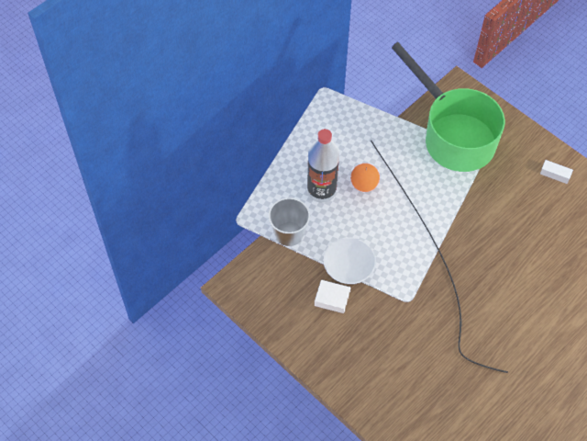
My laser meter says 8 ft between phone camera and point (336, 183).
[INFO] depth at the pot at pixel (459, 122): 8.5 ft
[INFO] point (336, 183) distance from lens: 8 ft
